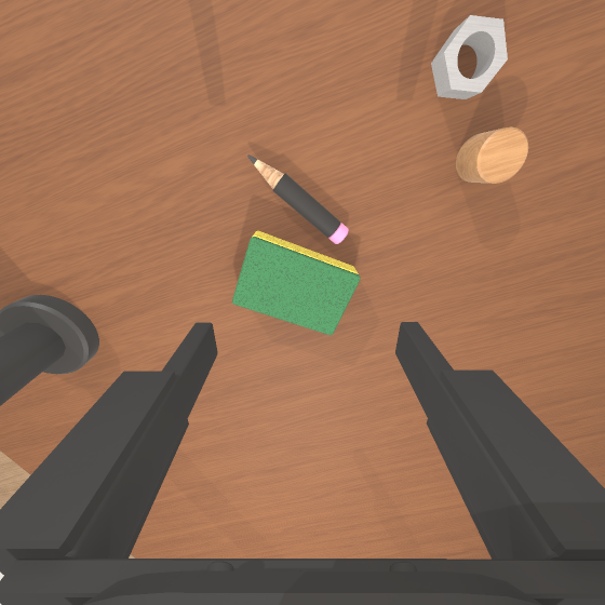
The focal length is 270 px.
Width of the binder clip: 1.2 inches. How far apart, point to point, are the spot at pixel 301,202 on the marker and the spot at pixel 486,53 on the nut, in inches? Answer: The distance is about 6.4 inches.
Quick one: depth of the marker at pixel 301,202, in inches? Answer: 8.8 inches from the camera.
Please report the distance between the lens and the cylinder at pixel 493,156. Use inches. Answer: 7.7 inches.
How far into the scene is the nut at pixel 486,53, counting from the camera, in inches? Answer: Roughly 7.4 inches from the viewpoint.
